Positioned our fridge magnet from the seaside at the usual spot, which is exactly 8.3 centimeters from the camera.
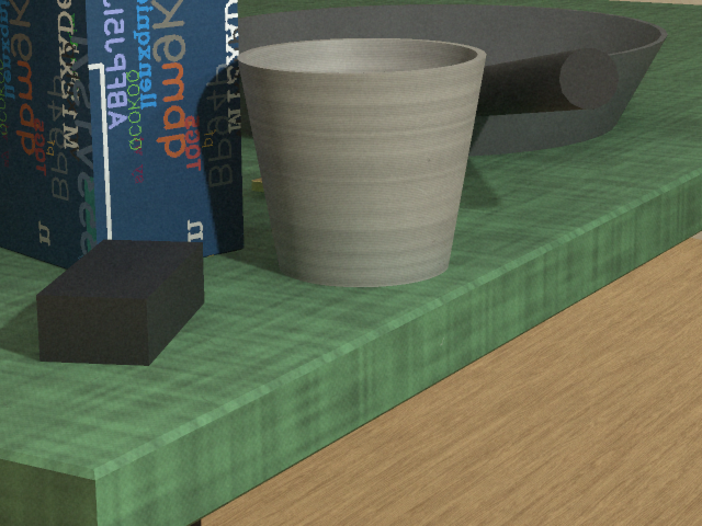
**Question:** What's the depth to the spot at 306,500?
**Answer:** 294.7 centimeters

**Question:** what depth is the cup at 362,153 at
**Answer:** 62.1 centimeters

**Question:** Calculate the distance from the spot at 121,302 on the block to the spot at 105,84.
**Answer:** 11.4 centimeters

